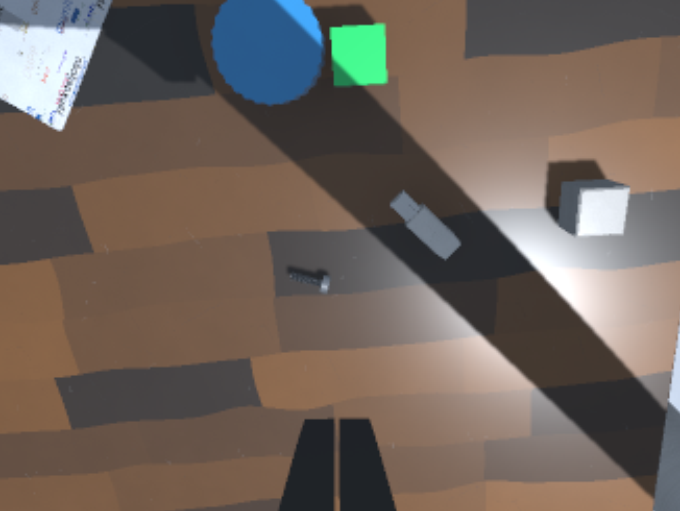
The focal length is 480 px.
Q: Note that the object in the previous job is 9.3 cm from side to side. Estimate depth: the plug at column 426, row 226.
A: I'd say 29.5 cm.
